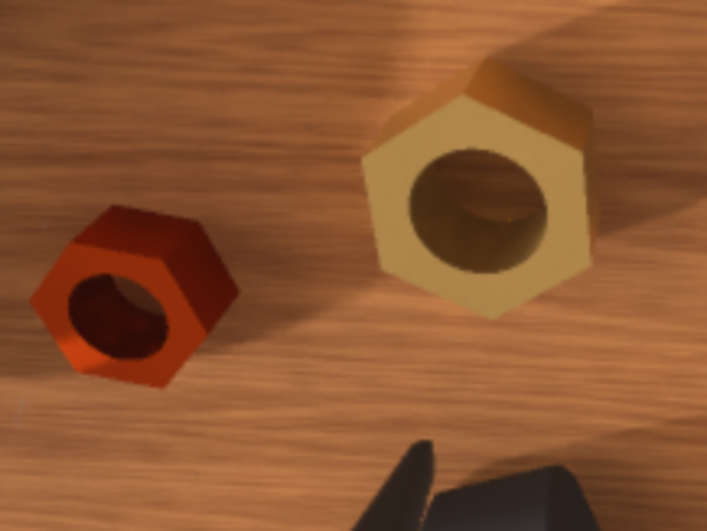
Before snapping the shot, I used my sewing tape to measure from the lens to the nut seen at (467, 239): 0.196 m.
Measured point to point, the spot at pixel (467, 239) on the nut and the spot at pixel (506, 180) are 0.014 m apart.
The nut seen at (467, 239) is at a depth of 0.196 m.
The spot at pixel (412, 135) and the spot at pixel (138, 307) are 0.088 m apart.
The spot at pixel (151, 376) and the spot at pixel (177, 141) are 0.048 m apart.
